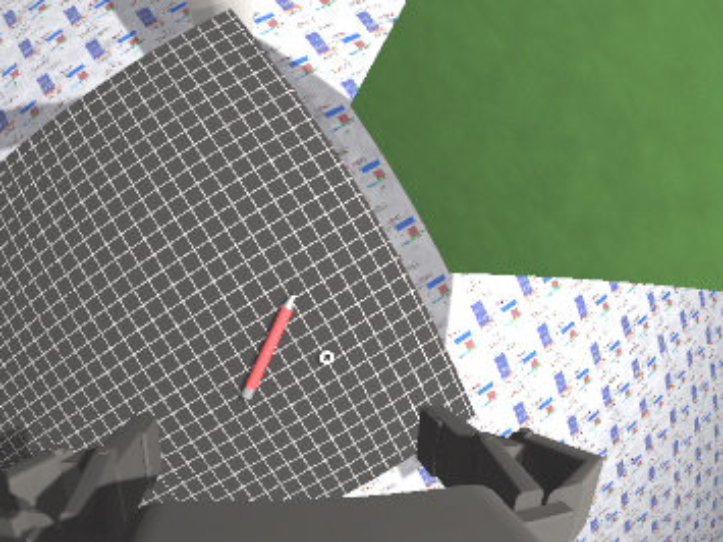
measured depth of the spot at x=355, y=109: 1204 mm
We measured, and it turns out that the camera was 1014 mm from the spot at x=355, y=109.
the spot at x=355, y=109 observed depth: 1014 mm
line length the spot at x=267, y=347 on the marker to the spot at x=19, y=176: 292 mm
